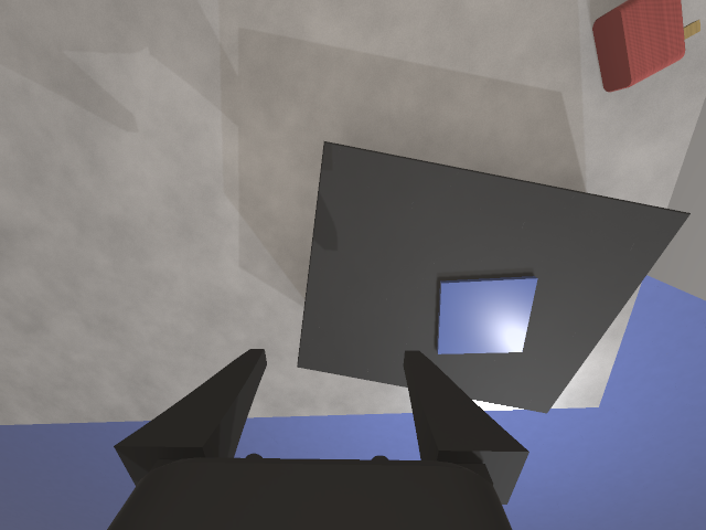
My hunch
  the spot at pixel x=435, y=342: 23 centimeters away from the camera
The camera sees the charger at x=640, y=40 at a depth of 15 centimeters.
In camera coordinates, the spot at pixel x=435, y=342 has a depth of 18 centimeters.
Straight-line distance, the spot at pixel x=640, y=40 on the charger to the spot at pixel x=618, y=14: 2 centimeters.
